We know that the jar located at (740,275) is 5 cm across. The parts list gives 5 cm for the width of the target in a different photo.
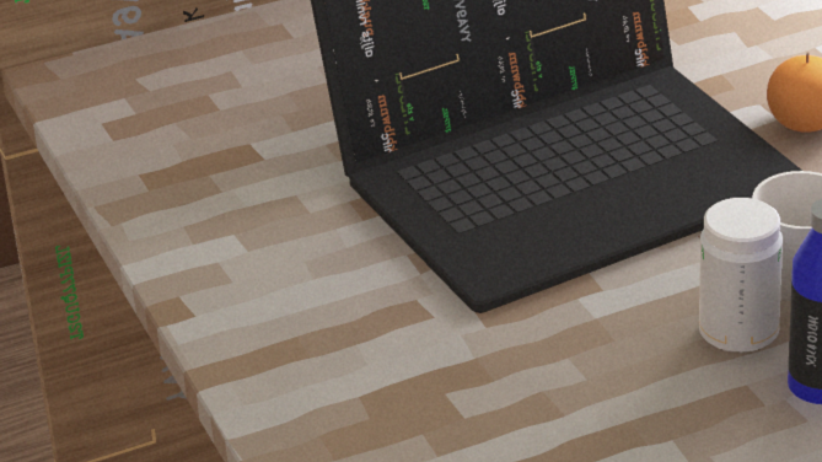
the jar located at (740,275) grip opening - 5 cm.
